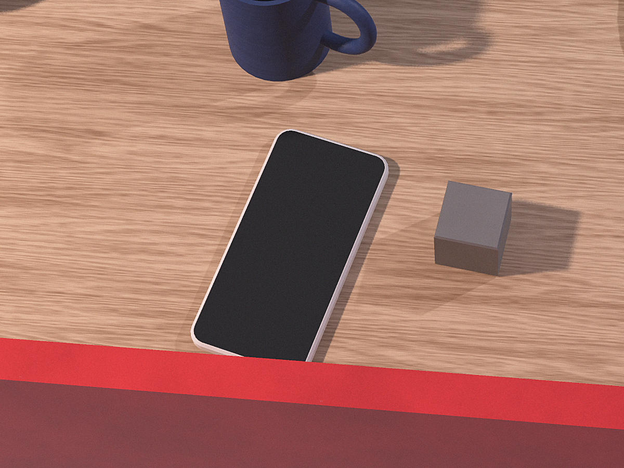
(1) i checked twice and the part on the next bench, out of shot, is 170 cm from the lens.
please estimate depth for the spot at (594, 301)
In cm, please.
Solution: 114.1 centimeters
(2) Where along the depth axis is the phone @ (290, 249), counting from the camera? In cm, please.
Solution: 116.1 centimeters
